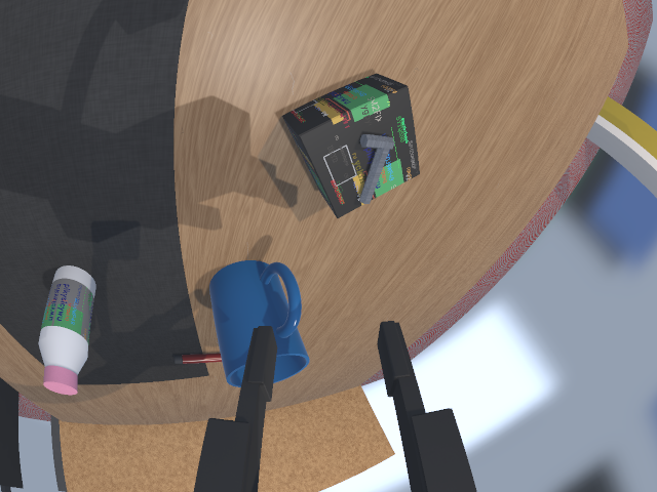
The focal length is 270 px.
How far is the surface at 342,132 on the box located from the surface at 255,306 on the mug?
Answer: 6 inches.
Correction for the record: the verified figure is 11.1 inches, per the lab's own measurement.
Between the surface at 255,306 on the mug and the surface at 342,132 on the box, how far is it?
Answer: 11.1 inches.
